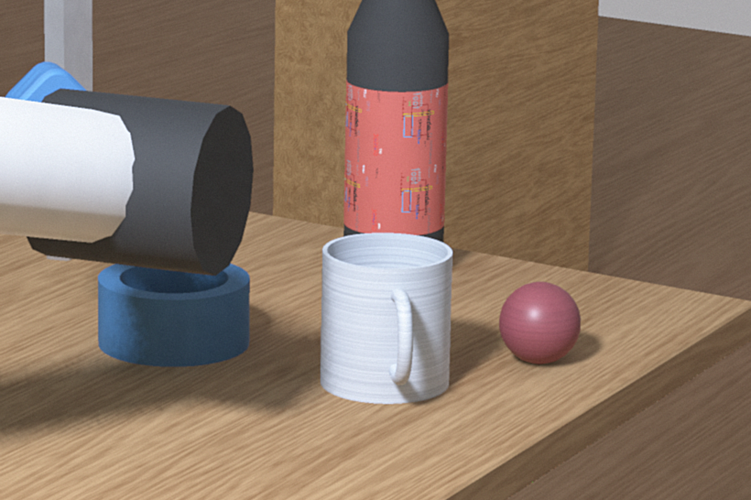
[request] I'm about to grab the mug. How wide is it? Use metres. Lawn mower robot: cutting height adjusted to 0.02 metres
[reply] 0.09 metres.
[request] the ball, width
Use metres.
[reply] 0.06 metres.
